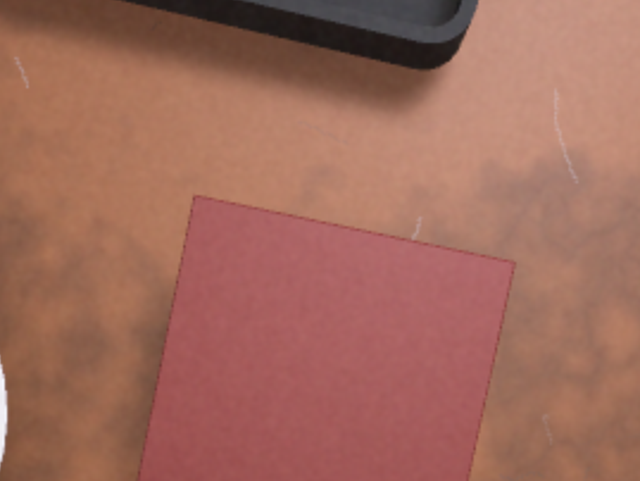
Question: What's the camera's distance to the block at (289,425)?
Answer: 5.5 inches

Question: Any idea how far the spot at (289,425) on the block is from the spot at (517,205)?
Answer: 3.2 inches

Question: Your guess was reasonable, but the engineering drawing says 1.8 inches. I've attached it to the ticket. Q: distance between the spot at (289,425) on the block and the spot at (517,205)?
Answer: 1.8 inches

